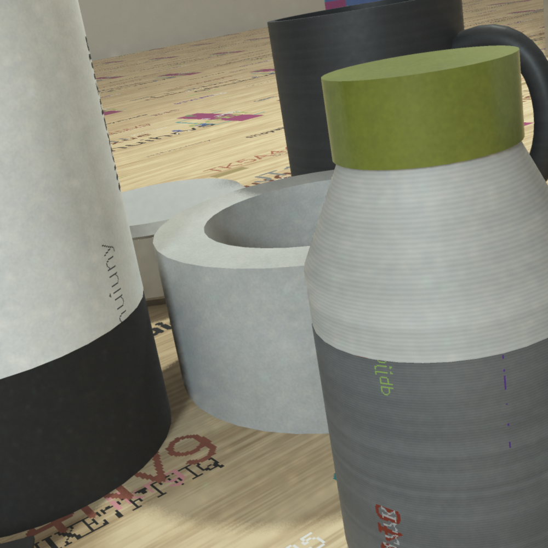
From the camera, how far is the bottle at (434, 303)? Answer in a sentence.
The depth of the bottle at (434, 303) is 11.5 cm.
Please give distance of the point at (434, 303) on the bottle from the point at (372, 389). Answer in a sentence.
Measured in 3D, the distance from the point at (434, 303) on the bottle to the point at (372, 389) is 1.8 cm.
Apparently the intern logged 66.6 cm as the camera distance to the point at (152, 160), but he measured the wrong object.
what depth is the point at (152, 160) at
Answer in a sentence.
Along the camera's viewing axis, the point at (152, 160) is 68 cm out.
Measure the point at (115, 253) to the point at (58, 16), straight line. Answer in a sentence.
The straight-line distance between the point at (115, 253) and the point at (58, 16) is 5.9 cm.
